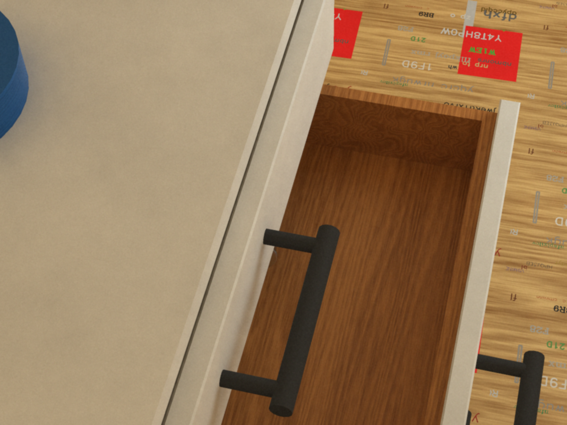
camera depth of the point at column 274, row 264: 71 centimeters.
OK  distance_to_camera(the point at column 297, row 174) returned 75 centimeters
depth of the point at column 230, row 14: 61 centimeters.
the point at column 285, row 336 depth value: 68 centimeters.
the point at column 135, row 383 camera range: 49 centimeters.
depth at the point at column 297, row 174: 75 centimeters.
